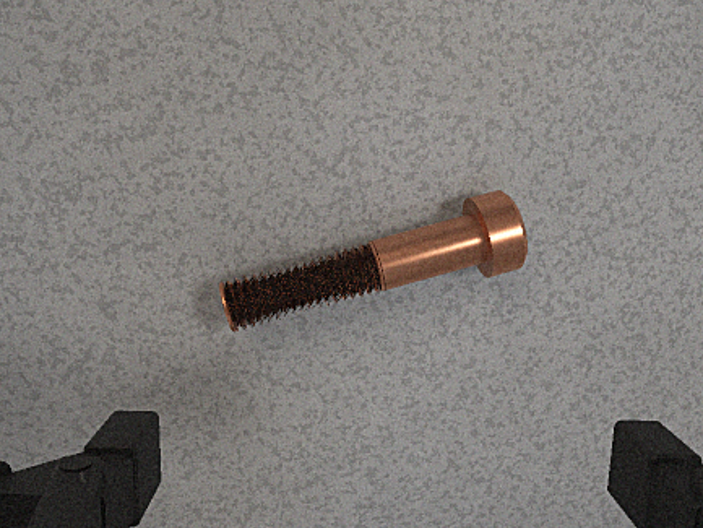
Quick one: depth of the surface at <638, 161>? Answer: About 27 centimetres.
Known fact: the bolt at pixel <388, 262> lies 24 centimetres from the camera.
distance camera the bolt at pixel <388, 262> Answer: 24 centimetres.
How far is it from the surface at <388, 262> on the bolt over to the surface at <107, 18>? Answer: About 13 centimetres.
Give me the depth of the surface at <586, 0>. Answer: About 25 centimetres.
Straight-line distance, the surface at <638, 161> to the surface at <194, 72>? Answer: About 18 centimetres.
